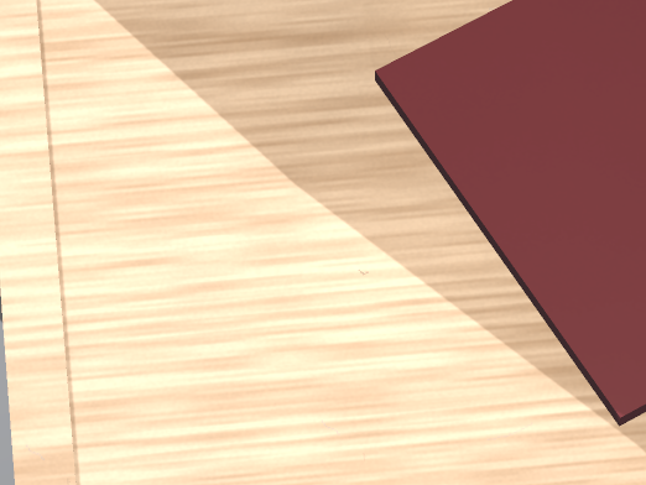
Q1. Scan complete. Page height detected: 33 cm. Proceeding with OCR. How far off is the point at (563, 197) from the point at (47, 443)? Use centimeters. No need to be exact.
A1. 10

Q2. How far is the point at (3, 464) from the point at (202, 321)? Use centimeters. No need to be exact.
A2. 39

